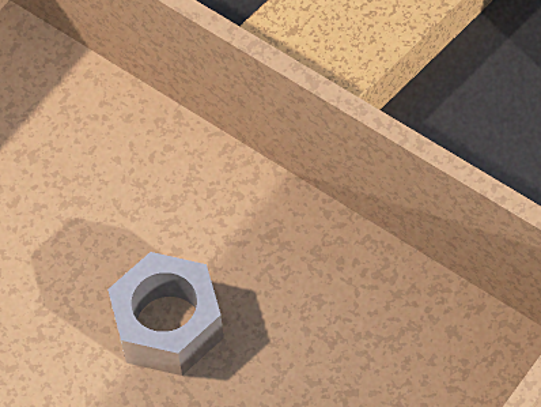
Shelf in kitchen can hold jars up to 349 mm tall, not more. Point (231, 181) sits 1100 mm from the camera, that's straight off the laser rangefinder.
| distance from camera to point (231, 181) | 1100 mm |
